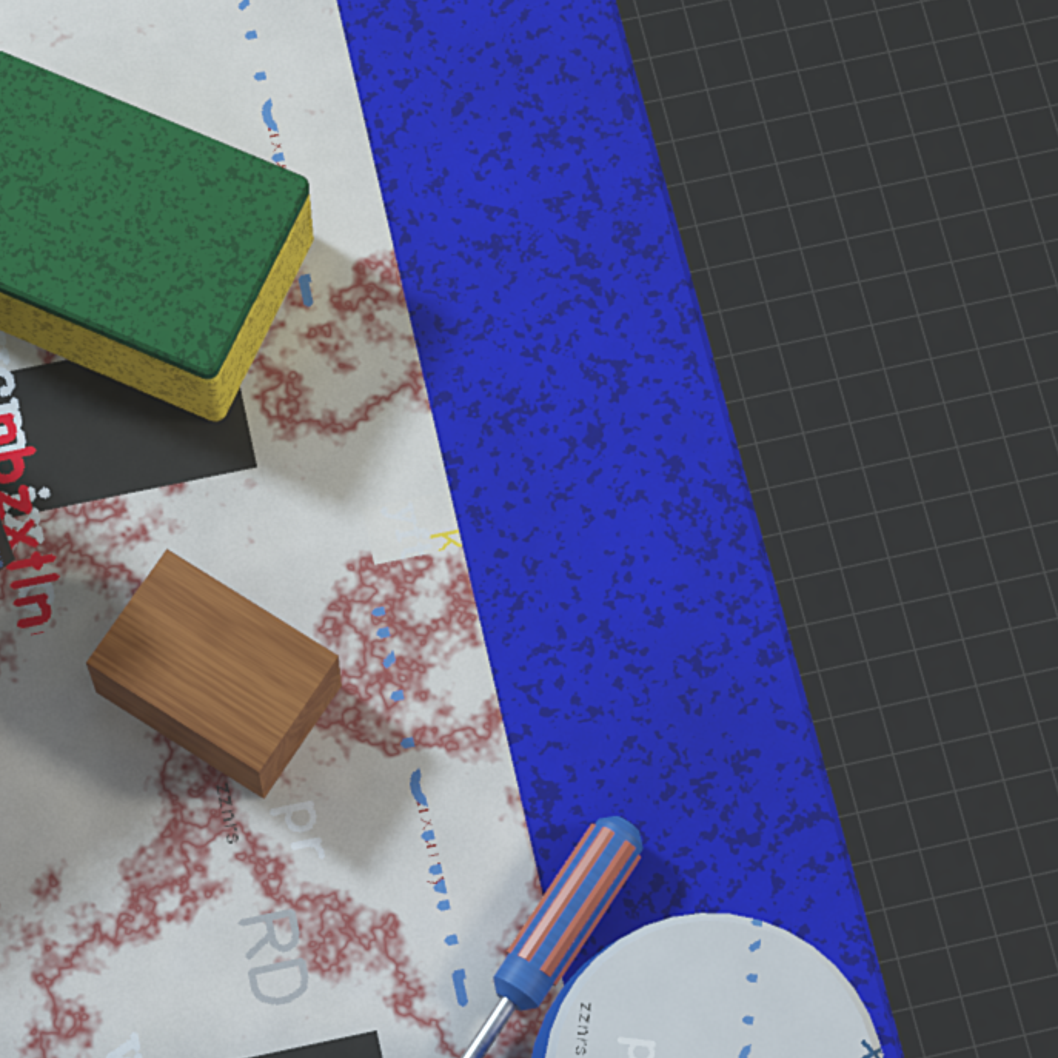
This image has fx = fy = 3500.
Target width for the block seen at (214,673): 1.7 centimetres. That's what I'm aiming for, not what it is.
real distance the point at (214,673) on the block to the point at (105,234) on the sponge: 11.9 centimetres.
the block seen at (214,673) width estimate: 5.6 centimetres.
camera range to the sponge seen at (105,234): 90.4 centimetres.
